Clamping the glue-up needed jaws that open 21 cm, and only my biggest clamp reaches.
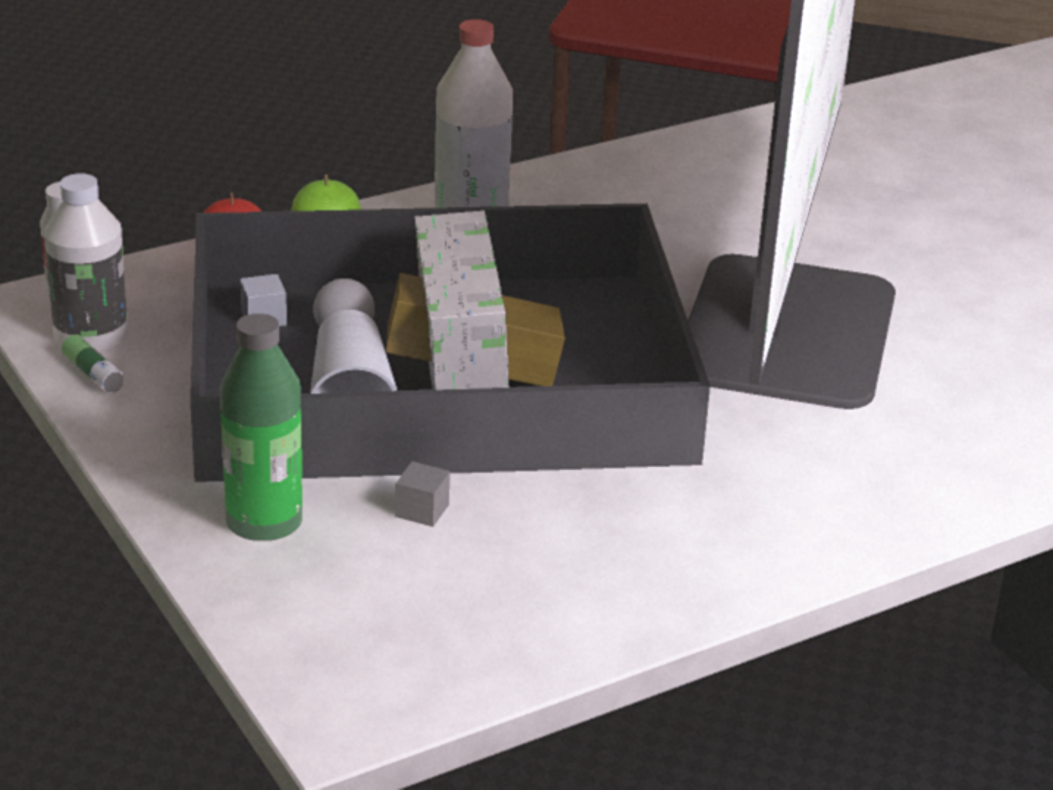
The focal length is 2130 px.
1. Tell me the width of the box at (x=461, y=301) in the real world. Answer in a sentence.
The span of the box at (x=461, y=301) from edge to edge is 6 cm.
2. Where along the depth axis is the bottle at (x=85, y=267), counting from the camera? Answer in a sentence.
The distance between the lens and the bottle at (x=85, y=267) is 177 cm.
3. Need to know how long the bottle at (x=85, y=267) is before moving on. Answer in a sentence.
Along its longest axis, the bottle at (x=85, y=267) measures 15 cm.
